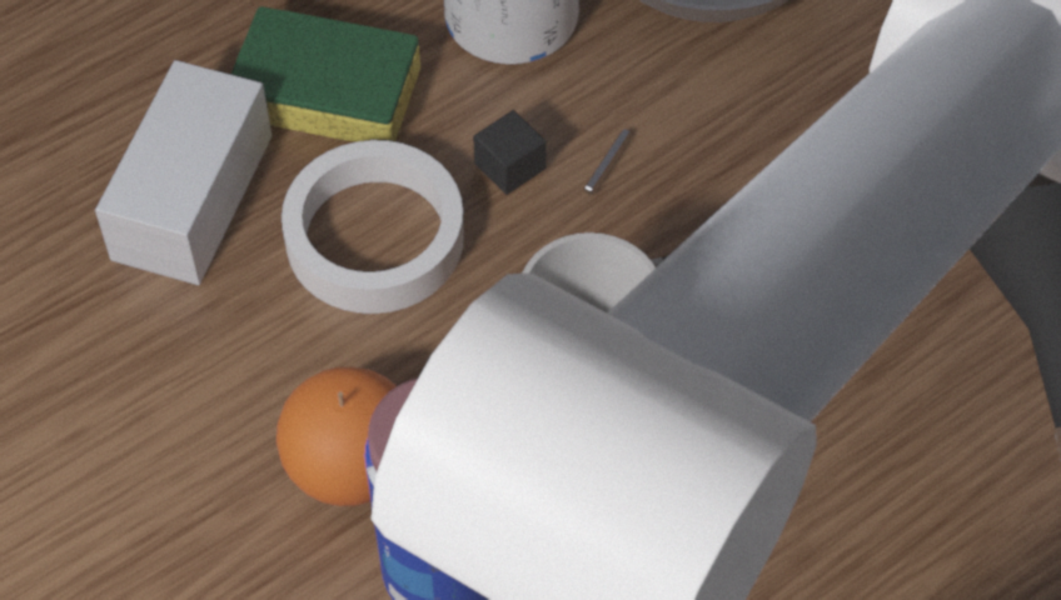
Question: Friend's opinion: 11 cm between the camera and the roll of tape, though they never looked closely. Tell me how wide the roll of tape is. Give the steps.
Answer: Depth ~ 115.6 cm
Opposite edges: (285, 235), (461, 218)
Apparent size = sqrt((461 - 285)**2 + (235 - 218)**2) = 177 px
Focal length ~ 2150 px
True size = depth * apparent size / focal length = 115.6 * 177 / 2150 = 9.5 cm
